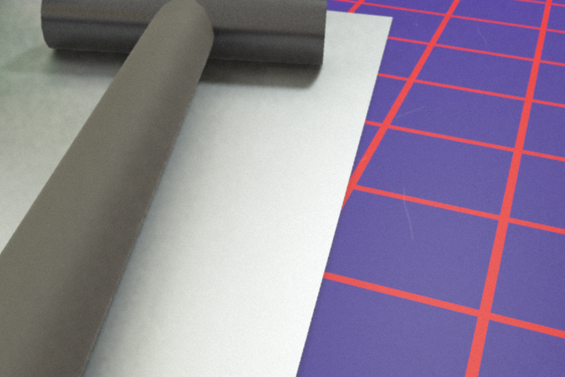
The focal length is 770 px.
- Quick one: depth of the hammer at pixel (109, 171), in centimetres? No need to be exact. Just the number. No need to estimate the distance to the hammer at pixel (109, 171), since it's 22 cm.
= 22
